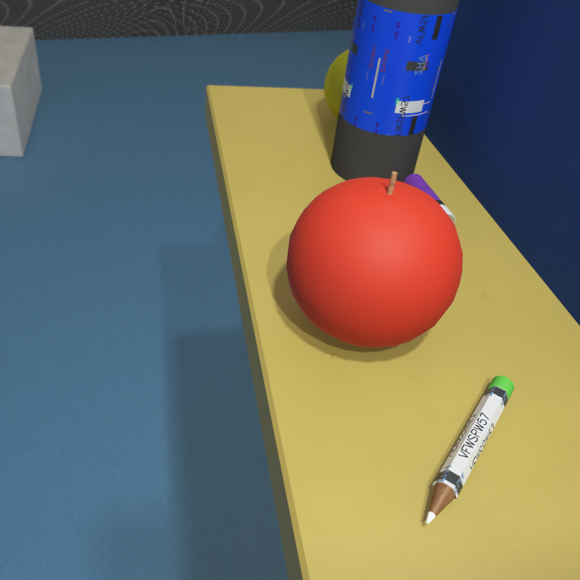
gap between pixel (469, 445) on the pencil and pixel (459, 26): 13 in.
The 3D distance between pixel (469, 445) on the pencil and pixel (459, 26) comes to 13 in.
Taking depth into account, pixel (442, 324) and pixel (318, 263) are 4 in apart.
